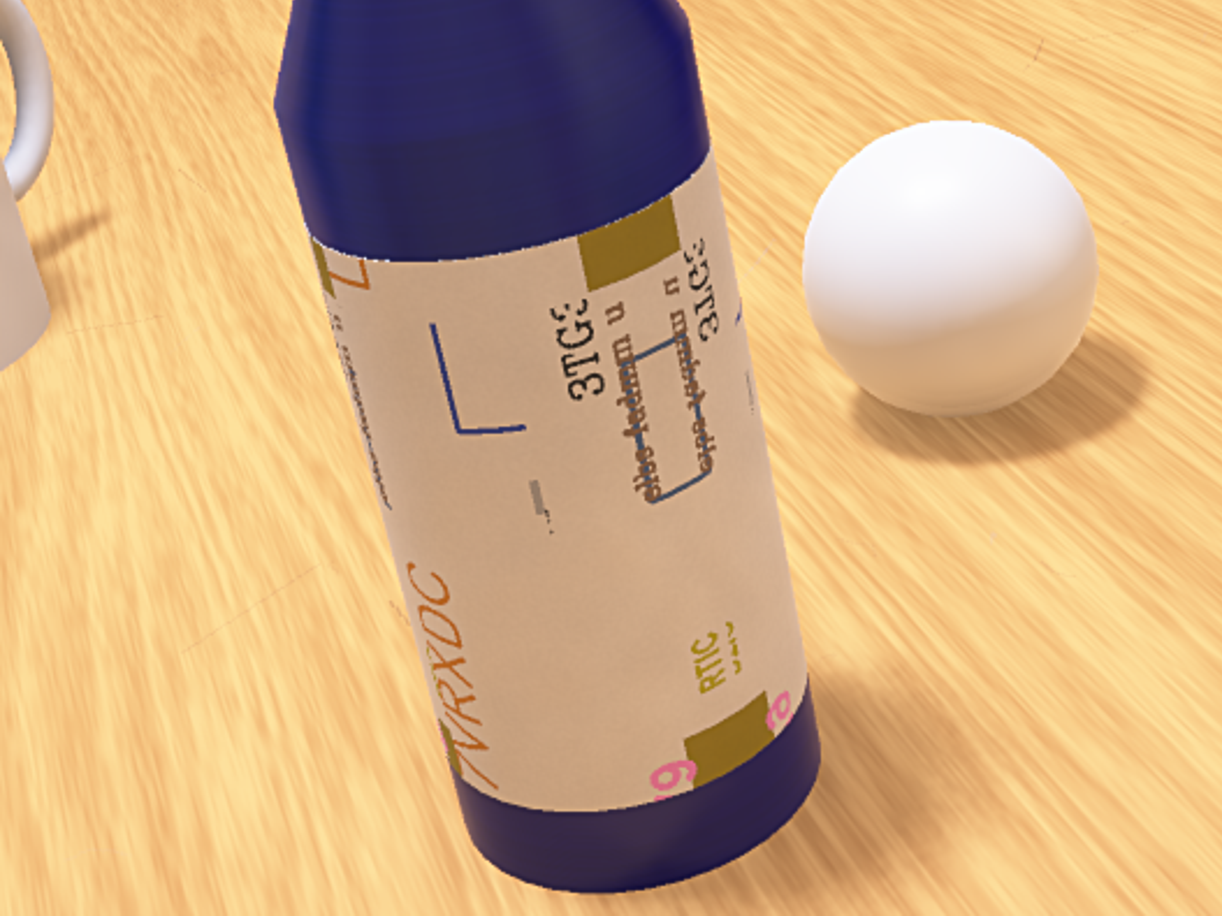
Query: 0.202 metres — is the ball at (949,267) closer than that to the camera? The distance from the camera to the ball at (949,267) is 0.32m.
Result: Nope.
